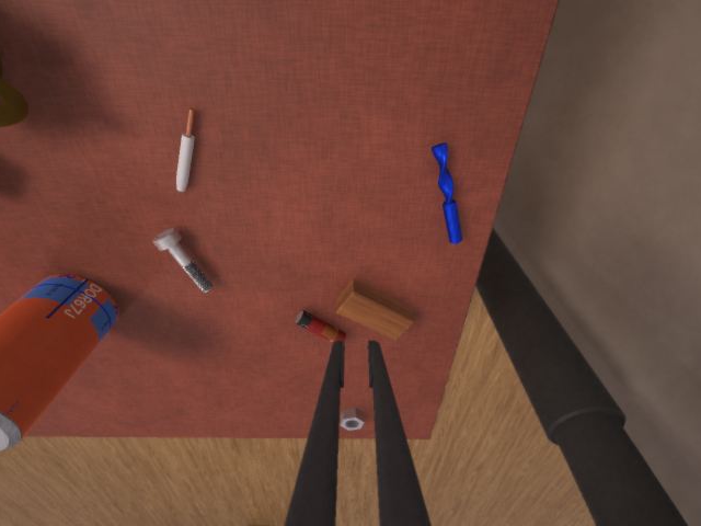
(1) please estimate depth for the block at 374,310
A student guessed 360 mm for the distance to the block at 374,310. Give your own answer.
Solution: Around 293 mm.
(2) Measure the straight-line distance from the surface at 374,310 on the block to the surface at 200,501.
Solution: Around 2512 mm.
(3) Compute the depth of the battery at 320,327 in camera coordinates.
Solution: Around 316 mm.
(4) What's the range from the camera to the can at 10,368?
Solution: Around 224 mm.
